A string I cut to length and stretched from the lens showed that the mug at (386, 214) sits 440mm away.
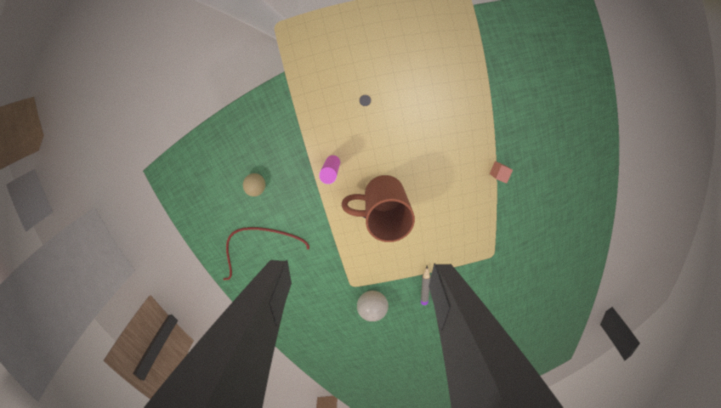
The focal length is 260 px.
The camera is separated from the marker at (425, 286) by 514mm.
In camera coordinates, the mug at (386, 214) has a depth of 440mm.
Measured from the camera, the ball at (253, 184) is 396mm away.
